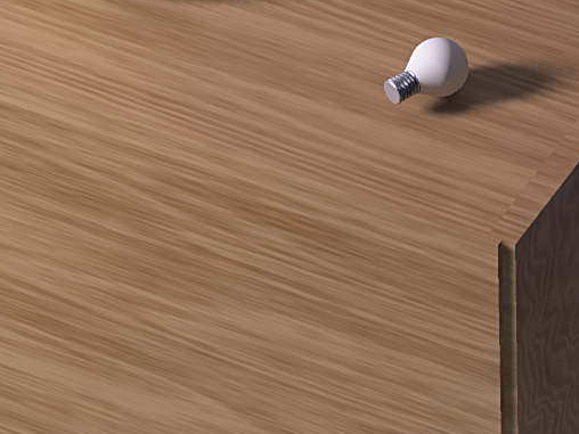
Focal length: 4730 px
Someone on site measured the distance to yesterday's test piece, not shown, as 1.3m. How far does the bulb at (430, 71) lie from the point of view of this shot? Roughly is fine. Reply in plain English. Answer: 2.1m or so.
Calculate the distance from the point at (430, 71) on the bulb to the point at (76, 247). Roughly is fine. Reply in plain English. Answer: That's roughly 0.2m.
